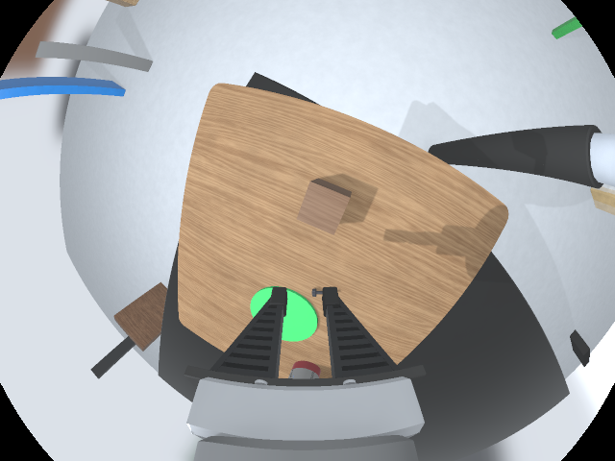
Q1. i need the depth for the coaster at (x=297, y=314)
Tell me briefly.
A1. The camera sees the coaster at (x=297, y=314) at a depth of 10.2 inches.

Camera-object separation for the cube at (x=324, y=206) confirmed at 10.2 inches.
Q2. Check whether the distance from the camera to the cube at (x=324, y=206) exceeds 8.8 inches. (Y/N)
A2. Y.

